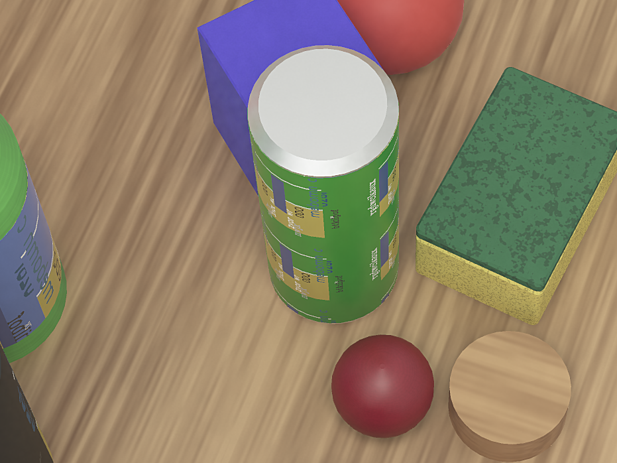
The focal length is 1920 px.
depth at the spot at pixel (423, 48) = 31.2 inches
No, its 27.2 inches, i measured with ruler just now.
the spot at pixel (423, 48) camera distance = 27.2 inches
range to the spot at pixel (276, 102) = 23 inches
